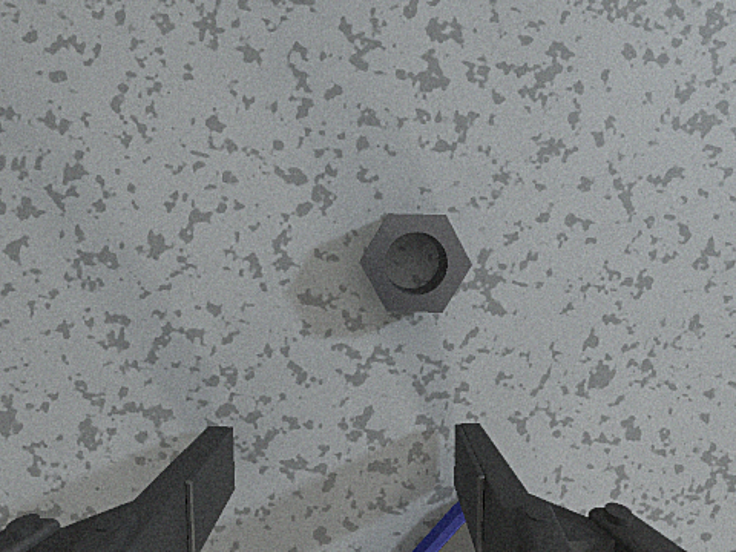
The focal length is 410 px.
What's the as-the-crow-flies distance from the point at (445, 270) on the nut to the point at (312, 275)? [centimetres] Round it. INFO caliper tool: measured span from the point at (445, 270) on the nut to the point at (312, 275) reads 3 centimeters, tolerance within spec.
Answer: 3
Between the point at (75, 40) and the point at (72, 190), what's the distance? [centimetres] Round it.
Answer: 3
